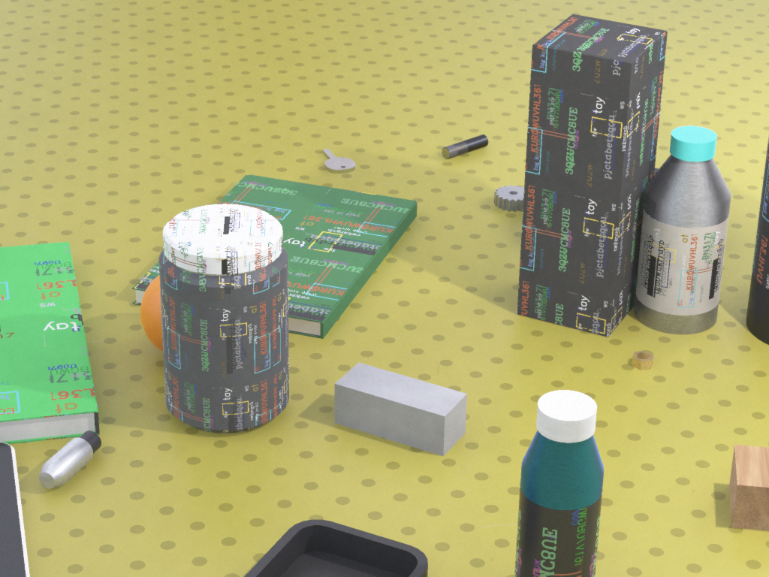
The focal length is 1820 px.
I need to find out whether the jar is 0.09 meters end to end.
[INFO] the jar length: 0.14 meters.
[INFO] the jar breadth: 0.08 meters.
